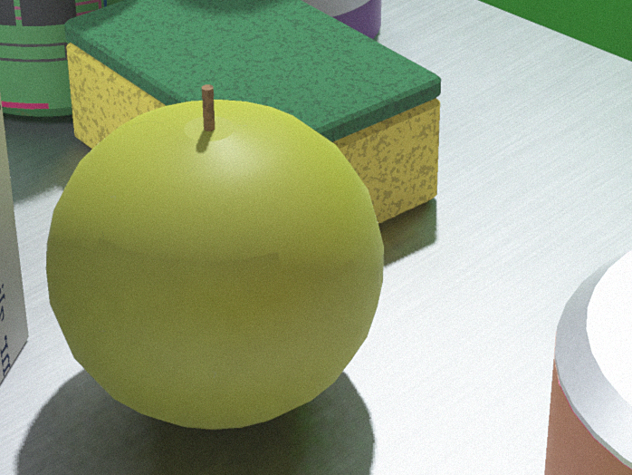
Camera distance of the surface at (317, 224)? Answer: Looks like 37.9 cm.
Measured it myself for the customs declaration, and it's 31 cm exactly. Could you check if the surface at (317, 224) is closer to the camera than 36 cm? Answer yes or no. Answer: yes
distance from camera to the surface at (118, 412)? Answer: That's 34.3 cm.
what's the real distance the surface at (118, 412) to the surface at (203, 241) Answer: 5.5 cm
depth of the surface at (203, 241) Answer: The camera is 30.3 cm from the surface at (203, 241).
